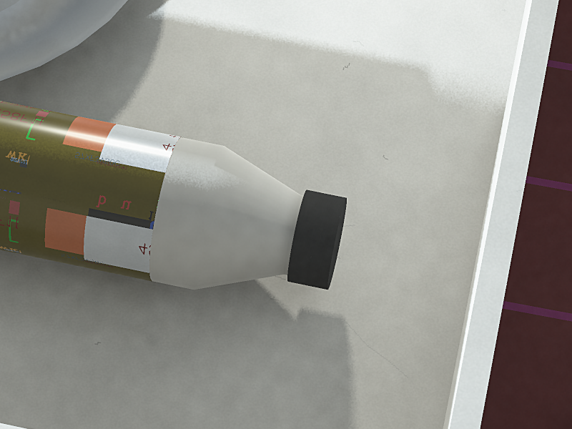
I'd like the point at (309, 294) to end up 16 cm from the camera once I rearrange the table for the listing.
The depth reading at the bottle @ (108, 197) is 63 cm.
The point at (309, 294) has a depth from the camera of 67 cm.
